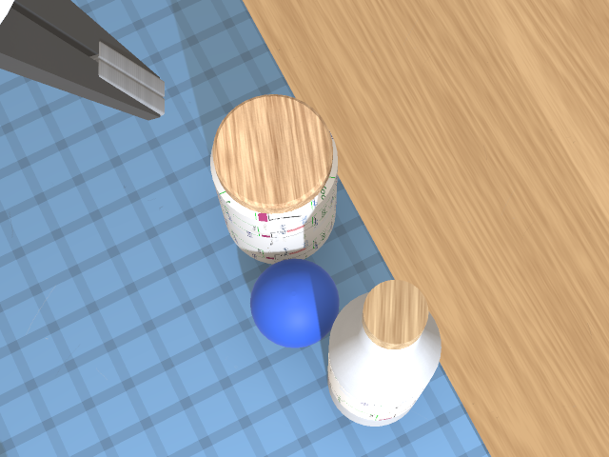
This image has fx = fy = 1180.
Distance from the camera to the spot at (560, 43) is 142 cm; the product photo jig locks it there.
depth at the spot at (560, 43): 142 cm
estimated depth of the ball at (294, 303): 58 cm
